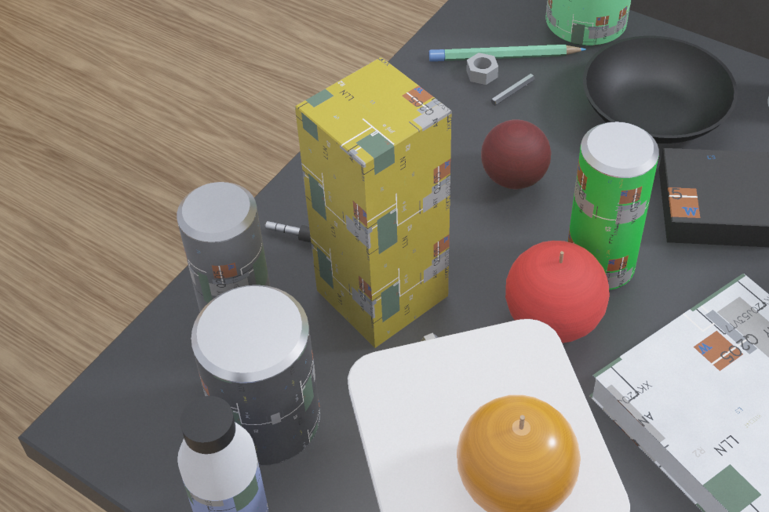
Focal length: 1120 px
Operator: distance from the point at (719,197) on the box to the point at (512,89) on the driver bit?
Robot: 21.3 cm
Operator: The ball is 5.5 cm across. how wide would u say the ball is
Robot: 5.5 cm
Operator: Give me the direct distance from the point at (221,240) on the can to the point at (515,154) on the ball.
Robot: 26.9 cm
